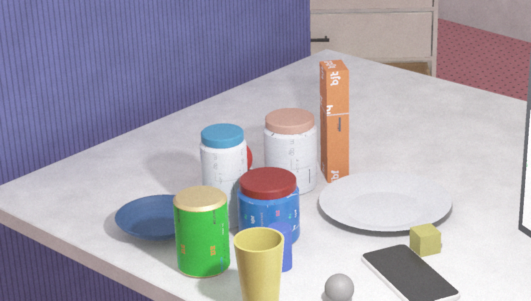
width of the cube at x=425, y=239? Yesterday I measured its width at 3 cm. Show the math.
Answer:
Physical size = 3.0 cm (your figure)
No estimate is needed, so the answer is 3.0 cm.
